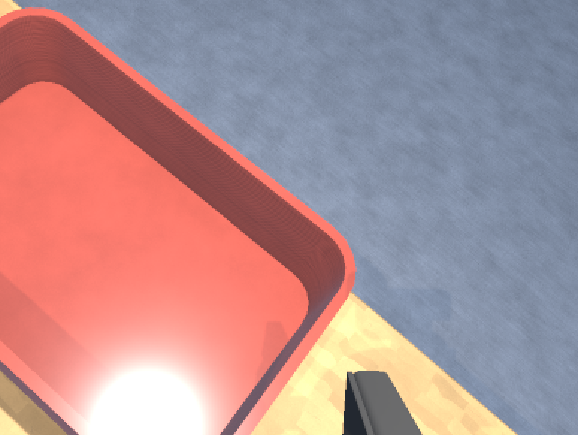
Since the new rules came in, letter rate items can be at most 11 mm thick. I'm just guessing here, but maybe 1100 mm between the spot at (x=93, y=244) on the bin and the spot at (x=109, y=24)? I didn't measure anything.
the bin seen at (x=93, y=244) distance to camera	389 mm
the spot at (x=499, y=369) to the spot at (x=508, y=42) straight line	860 mm
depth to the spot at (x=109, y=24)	1307 mm
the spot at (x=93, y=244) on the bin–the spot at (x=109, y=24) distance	1057 mm
